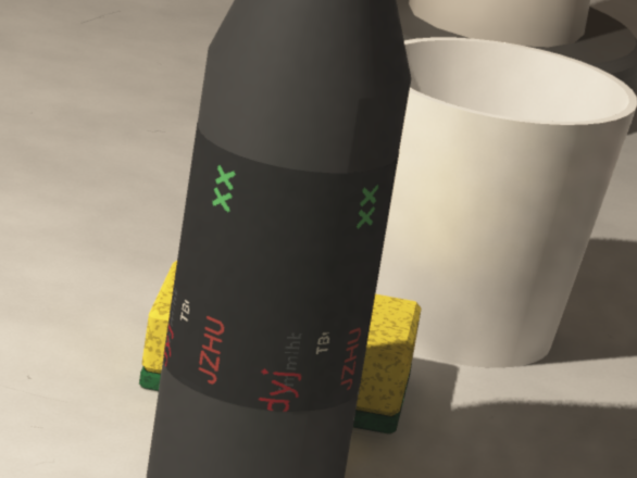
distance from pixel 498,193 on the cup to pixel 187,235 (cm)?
roughly 16.6cm
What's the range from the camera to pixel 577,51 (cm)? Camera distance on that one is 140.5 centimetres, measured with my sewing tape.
The depth is 140.5cm.
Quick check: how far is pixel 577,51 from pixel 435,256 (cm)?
Straight line: 29.6cm.
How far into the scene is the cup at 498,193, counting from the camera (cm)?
111.4cm.
